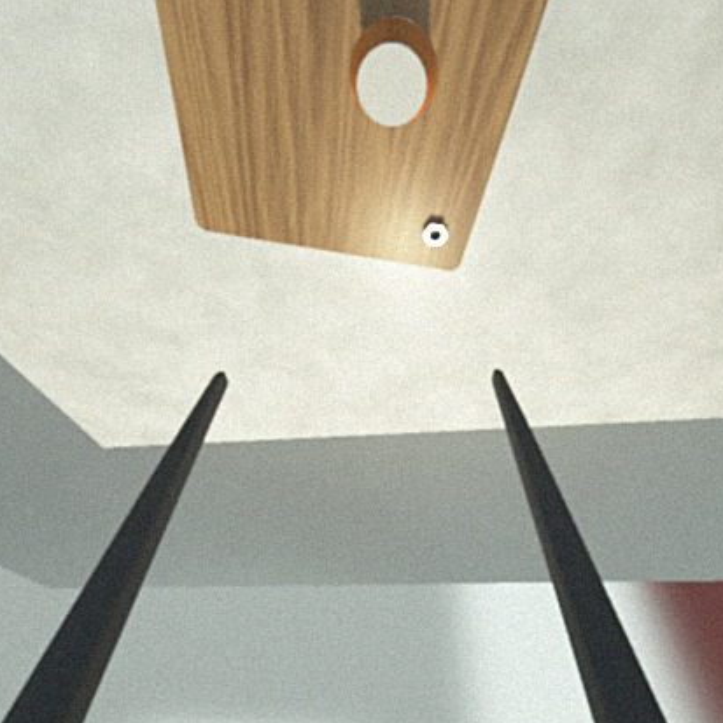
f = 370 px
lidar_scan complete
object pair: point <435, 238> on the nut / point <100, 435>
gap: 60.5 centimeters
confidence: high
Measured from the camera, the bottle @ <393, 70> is 14.8 centimeters away.
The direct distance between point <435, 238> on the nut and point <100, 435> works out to 60.5 centimeters.
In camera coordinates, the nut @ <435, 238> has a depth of 33.7 centimeters.
